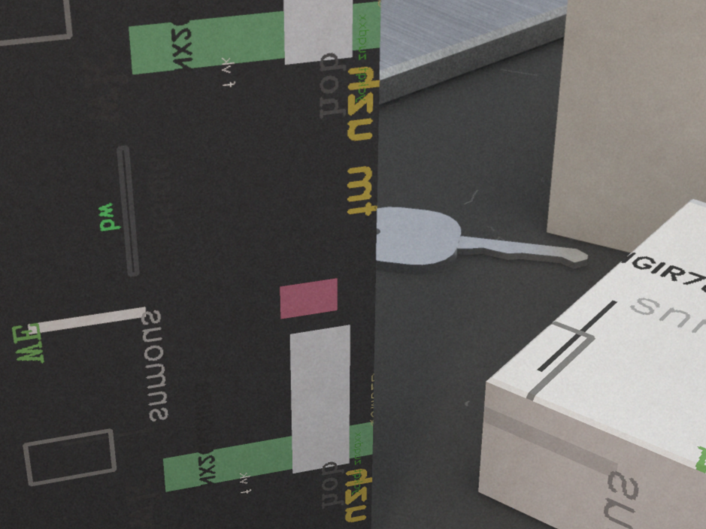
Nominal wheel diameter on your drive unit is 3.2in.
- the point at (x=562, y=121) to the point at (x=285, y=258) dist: 5.8in
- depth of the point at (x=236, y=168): 8.5in
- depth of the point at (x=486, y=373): 12.6in
